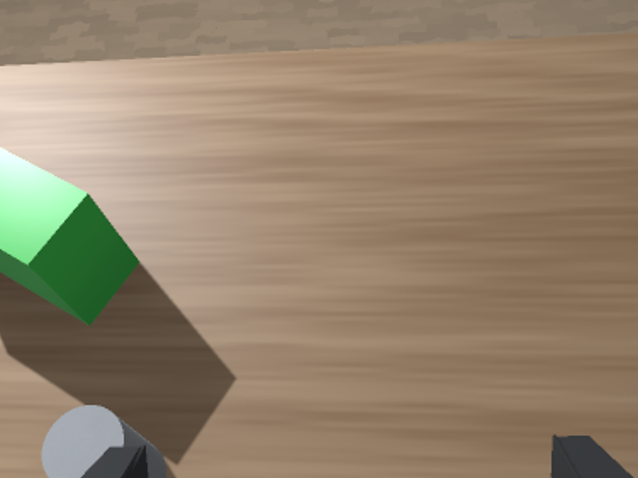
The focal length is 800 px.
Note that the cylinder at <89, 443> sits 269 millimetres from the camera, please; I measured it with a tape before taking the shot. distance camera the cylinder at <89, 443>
269 millimetres
